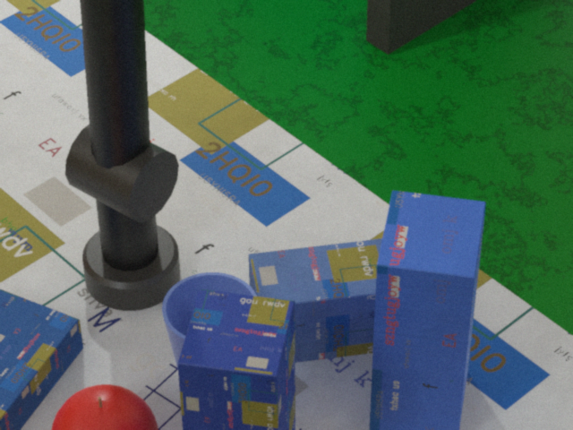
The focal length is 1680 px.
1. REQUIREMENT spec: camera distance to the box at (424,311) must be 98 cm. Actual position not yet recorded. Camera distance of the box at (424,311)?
approximately 123.6 cm
